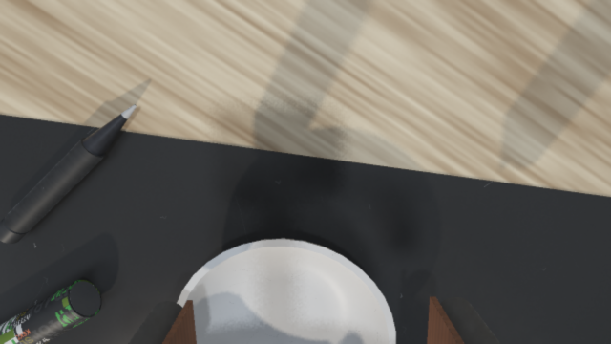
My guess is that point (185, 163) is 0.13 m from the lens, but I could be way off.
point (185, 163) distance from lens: 0.166 m
